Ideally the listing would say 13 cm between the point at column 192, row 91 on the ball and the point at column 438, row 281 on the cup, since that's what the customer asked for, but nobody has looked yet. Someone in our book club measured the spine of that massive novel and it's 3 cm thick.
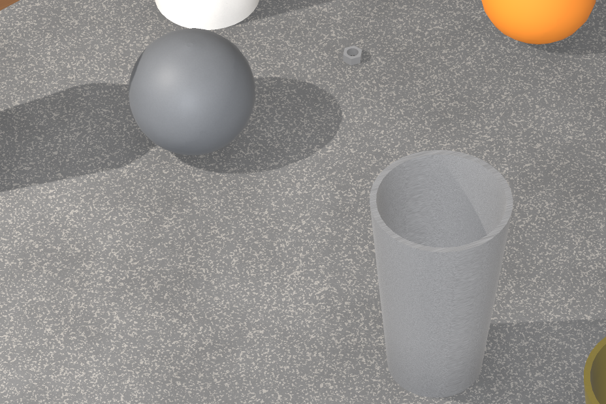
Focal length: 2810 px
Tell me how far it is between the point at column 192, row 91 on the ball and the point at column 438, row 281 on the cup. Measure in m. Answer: 0.21
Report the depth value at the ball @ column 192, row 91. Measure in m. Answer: 1.44
